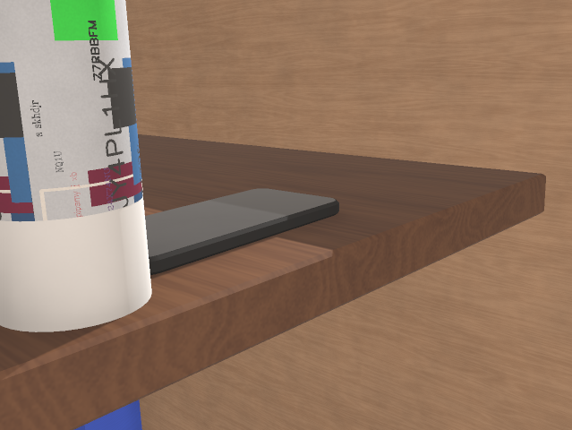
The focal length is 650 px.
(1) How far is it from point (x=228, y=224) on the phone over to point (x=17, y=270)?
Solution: 5 inches
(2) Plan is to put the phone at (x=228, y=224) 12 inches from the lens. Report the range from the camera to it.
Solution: 13 inches
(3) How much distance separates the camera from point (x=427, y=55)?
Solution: 32 inches
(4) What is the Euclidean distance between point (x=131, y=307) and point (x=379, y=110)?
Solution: 27 inches
